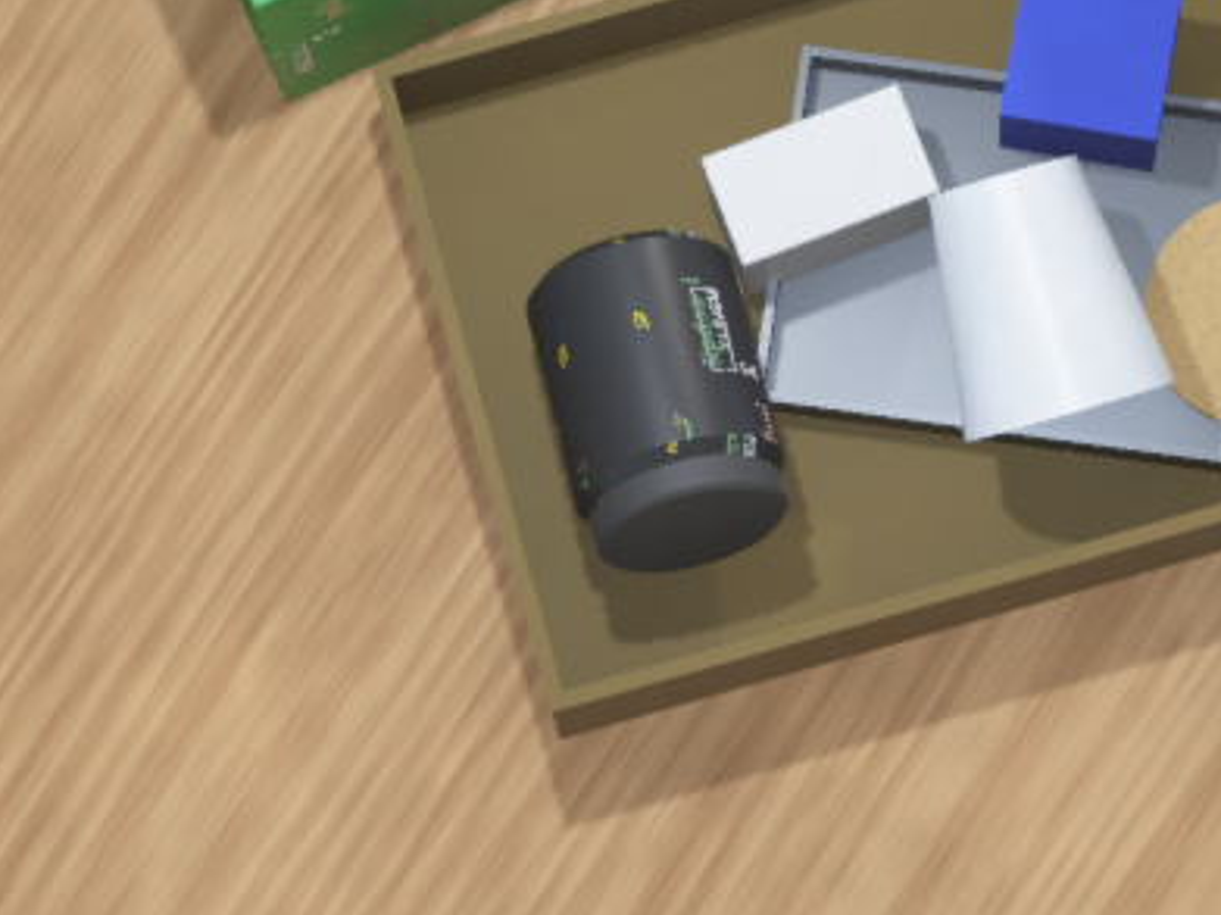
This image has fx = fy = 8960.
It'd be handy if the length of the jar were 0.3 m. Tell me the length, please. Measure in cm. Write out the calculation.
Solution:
Depth ≈ 341.8 cm
Edges: (615, 240), (702, 562)
Size in the image = √((702 - 615)² + (562 - 240)²) = 334 px
Actual size = depth · size in the image / focal length = 341.8 · 334 / 8960 = 12.7 cm
